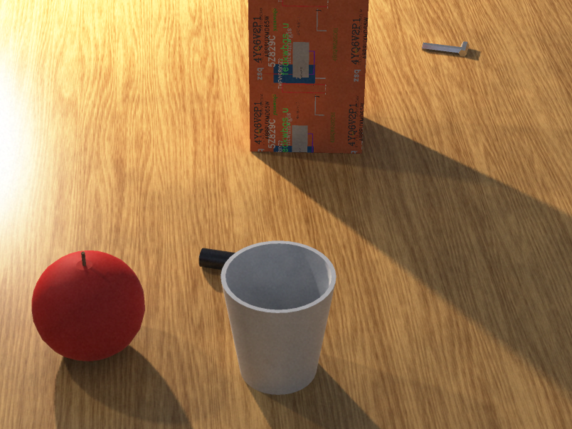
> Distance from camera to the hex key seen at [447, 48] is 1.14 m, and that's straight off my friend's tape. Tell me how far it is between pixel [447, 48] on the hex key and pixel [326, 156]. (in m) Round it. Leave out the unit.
0.19
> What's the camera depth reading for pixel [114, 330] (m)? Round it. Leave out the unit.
0.8
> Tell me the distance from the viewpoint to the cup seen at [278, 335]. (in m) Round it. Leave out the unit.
0.77
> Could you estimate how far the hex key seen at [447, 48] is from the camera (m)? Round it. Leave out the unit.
1.14
